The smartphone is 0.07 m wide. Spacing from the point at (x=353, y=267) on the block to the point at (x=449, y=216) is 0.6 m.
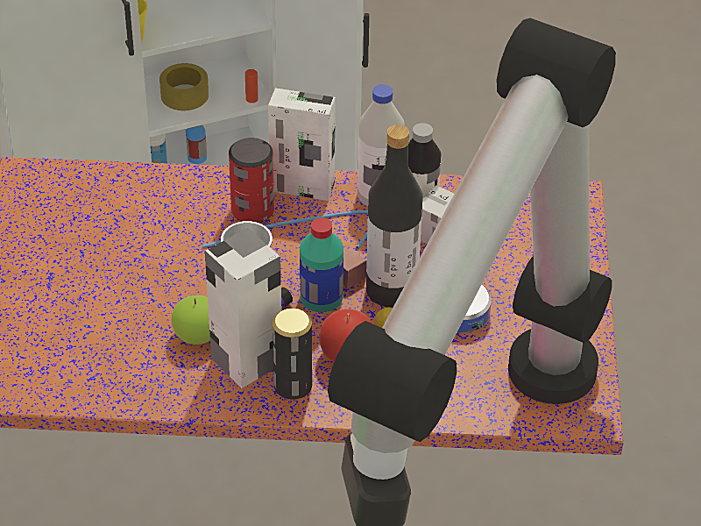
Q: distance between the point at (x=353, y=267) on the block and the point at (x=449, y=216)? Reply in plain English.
Measured in 3D, the distance from the point at (x=353, y=267) on the block to the point at (x=449, y=216) is 0.6 m.

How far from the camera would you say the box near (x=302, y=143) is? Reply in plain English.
The box near (x=302, y=143) sits 2.29 m from the camera.

